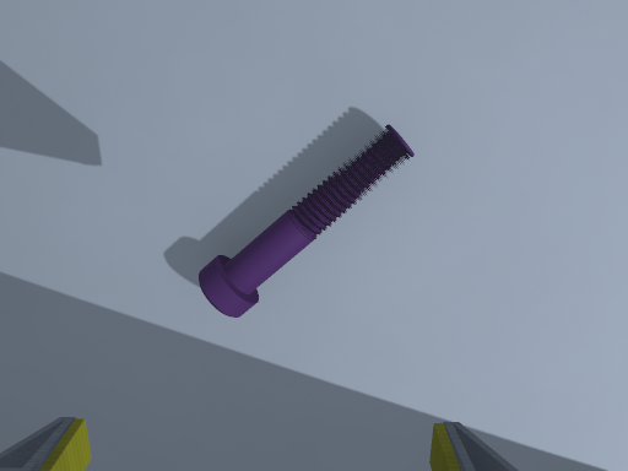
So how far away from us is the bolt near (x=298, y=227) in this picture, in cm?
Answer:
18.2 centimetres
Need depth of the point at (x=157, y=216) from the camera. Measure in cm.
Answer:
20.1 centimetres
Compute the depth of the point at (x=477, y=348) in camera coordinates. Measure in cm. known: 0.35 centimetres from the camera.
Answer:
0.35 centimetres can't be right. It looks like about 21.9 centimetres.
